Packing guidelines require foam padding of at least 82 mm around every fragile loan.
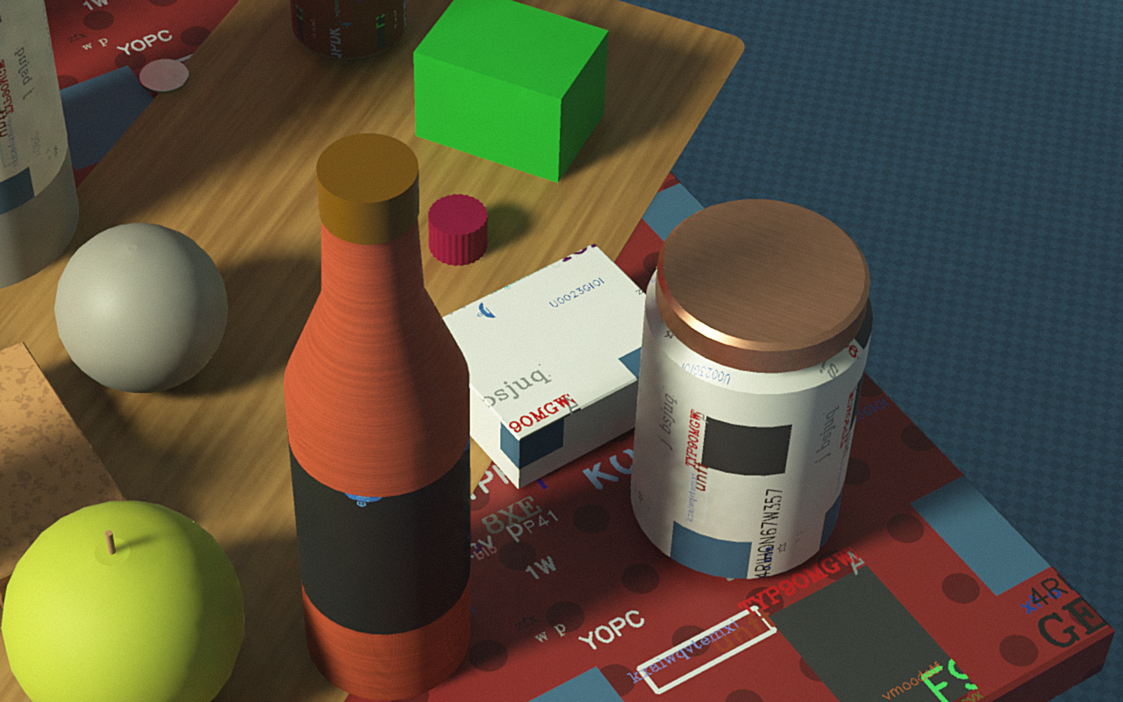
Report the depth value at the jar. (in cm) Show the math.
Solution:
Physical size: about 7.8 cm
Opposite edges: (639, 377), (858, 399)
Size in the image = sqrt((858 - 639)^2 + (399 - 377)^2) = 220 px
Focal length: about 2340 px
Distance = focal length * physical size / size in the image = 2340 * 7.8 / 220 = 83.0 cm
